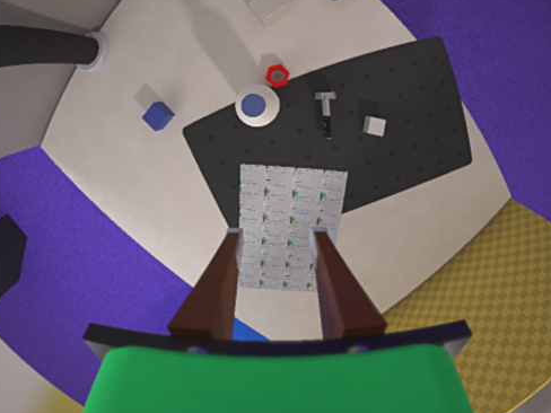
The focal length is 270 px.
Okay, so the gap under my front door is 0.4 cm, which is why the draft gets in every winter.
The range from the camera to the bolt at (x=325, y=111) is 46 cm.
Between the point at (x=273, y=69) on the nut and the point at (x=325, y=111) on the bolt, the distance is 11.8 cm.
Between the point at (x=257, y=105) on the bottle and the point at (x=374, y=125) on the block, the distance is 24.7 cm.
